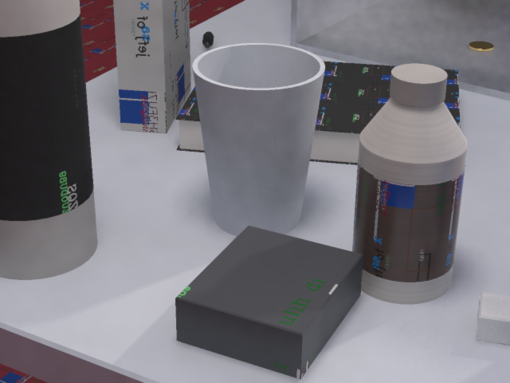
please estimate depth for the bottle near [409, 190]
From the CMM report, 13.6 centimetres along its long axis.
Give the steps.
Real size ≈ 13.6 cm (from the question)
Opposite edges: (398, 303), (420, 63)
Size in pixels = √((420 − 398)² + (303 − 63)²) = 241 px
Focal length ≈ 1000 px
Distance from the camera = focal length × real size ÷ size in pixels = 1000 × 13.6 ÷ 241 = 56.4 cm
